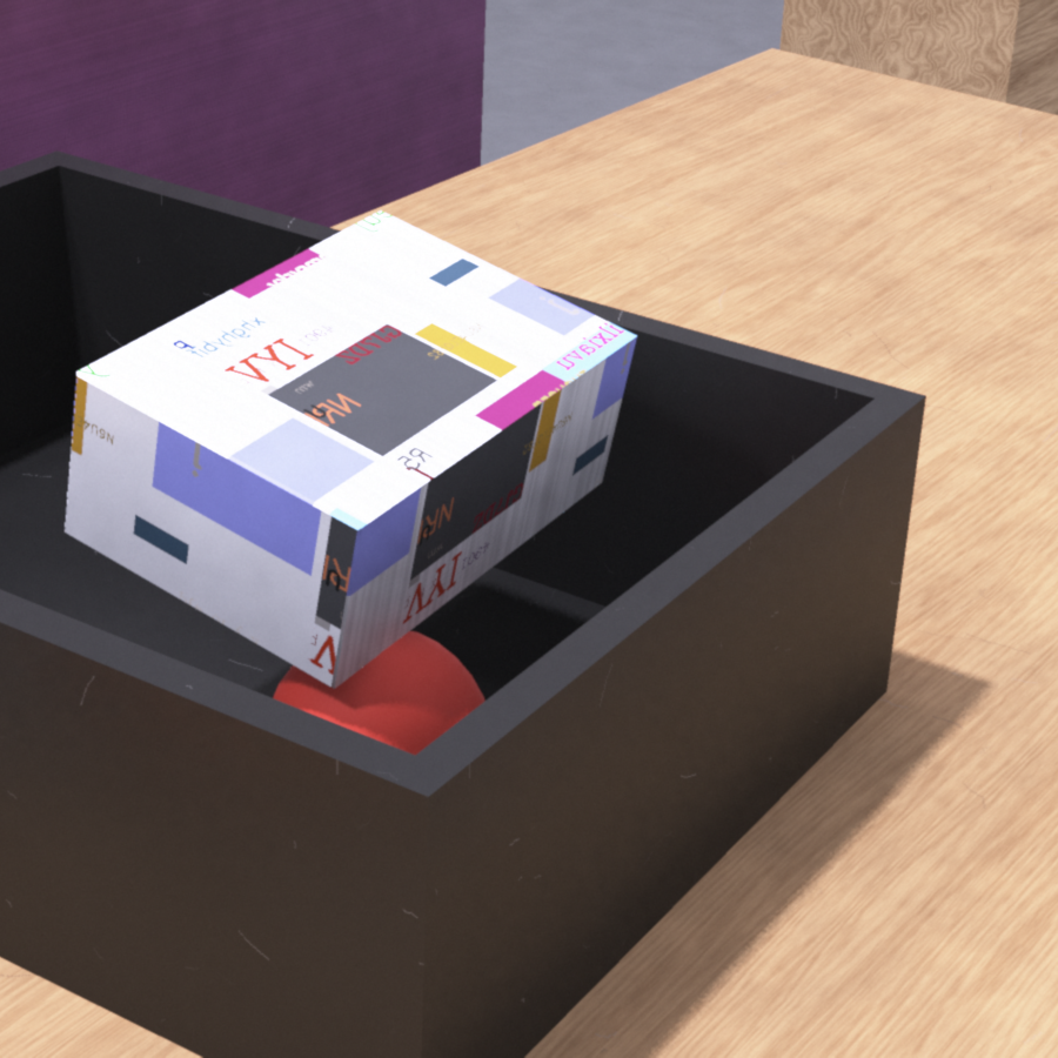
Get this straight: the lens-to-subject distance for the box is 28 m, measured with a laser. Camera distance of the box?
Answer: Roughly 27.6 in. The 28 m figure must have the wrong number or unit.
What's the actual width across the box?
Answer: Approximately 5.5 in
